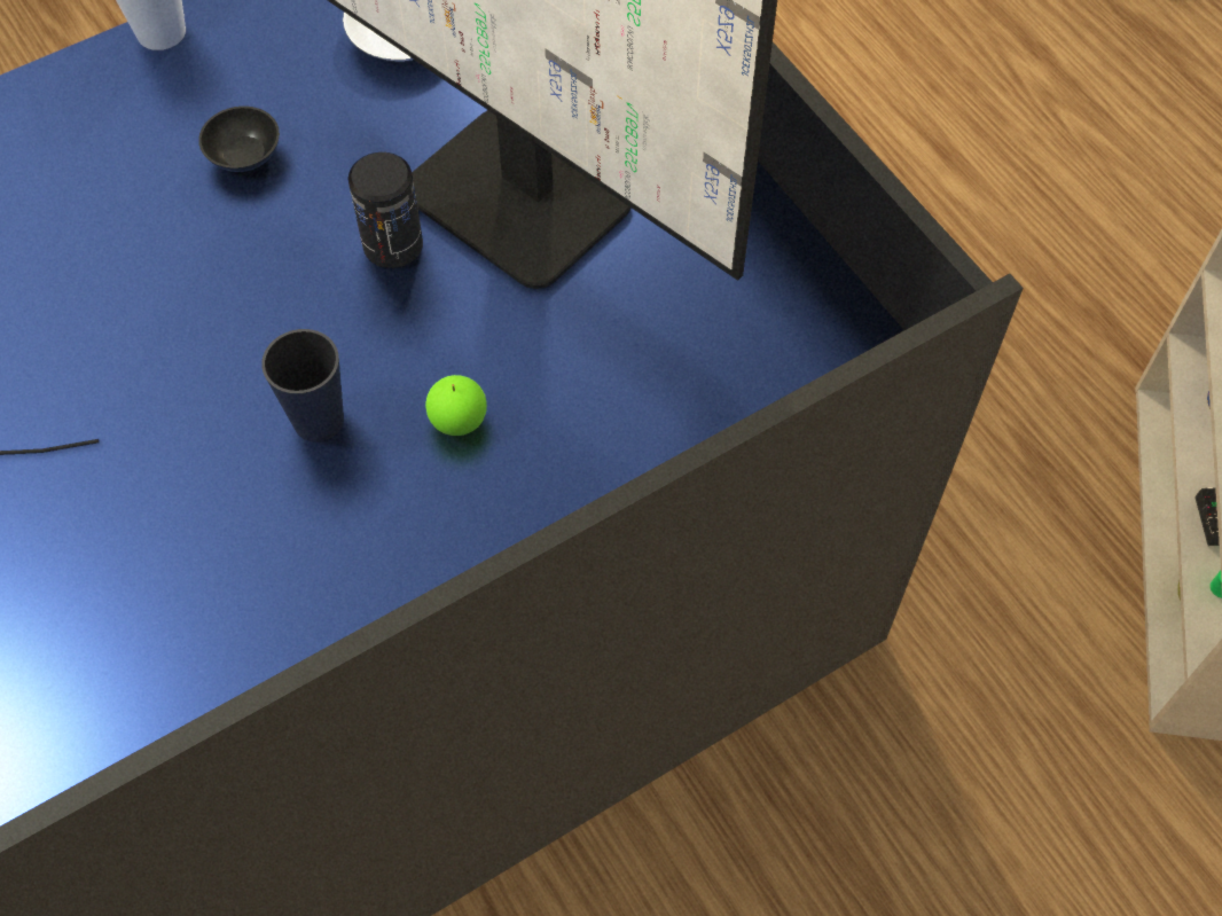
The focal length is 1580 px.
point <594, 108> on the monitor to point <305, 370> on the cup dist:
39 cm
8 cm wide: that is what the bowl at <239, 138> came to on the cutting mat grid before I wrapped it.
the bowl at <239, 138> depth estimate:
175 cm
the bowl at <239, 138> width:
8 cm
